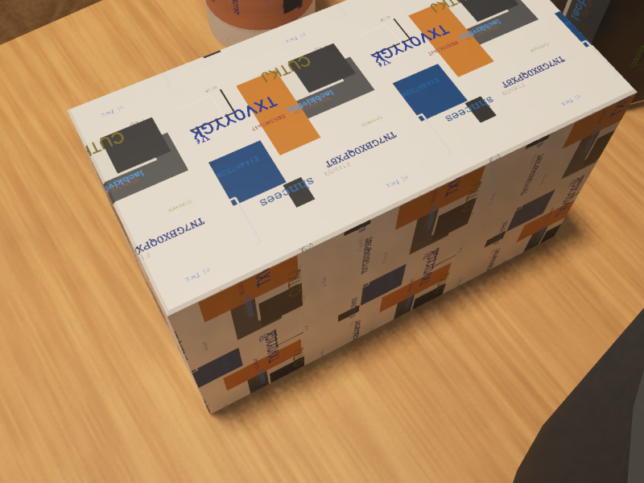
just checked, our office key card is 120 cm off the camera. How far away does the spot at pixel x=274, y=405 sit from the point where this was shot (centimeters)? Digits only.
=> 24
